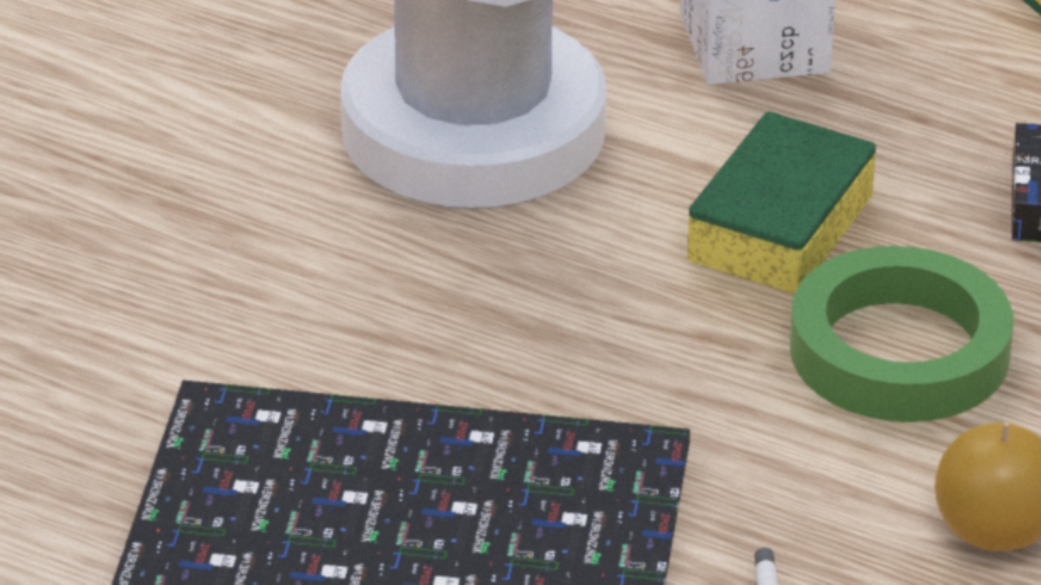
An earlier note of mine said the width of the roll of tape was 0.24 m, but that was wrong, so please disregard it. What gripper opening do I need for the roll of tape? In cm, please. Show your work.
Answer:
Distance from the camera ≈ 189.6 cm
Endpoints: (790, 333), (1012, 333)
Apparent span = 1012 − 790 = 222 px
Focal length ≈ 3870 px
Physical span = distance from the camera × apparent span / focal length = 189.6 × 222 / 3870 = 10.9 cm
